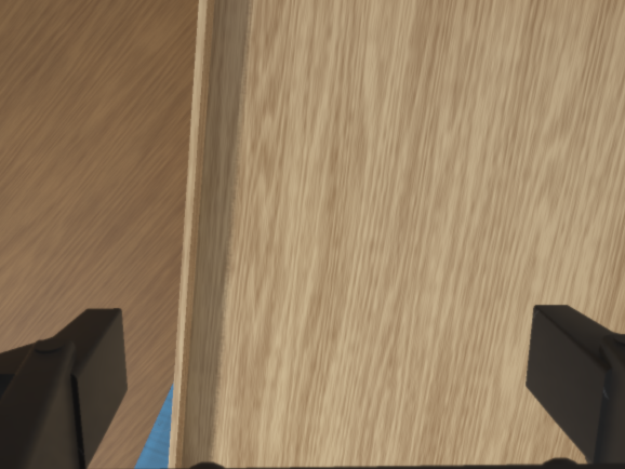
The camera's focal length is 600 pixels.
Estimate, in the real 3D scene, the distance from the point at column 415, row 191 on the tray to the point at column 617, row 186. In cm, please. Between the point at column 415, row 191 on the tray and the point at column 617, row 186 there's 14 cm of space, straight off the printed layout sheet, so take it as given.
14

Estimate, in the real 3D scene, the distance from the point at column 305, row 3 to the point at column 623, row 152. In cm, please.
23.7

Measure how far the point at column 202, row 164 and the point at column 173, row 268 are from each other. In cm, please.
8

